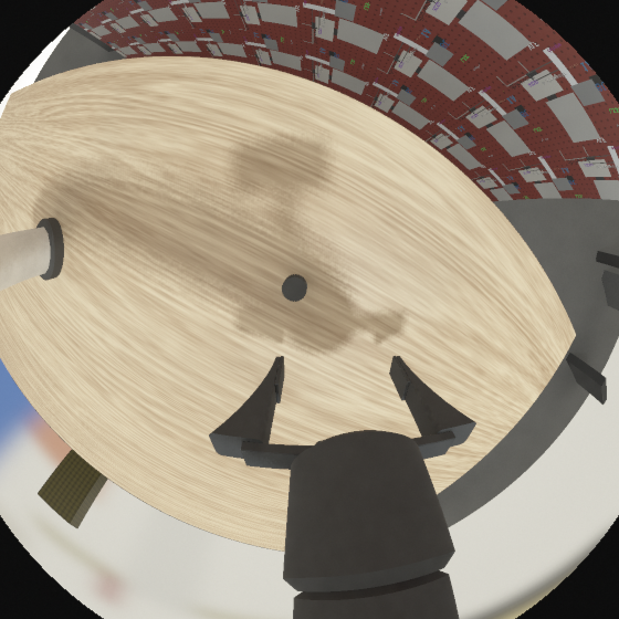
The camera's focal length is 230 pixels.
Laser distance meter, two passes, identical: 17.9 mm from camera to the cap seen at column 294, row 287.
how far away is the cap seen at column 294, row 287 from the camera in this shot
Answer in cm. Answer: I think there's been a mix-up: it looks like 17.9 centimeters, not 17.9 mm.
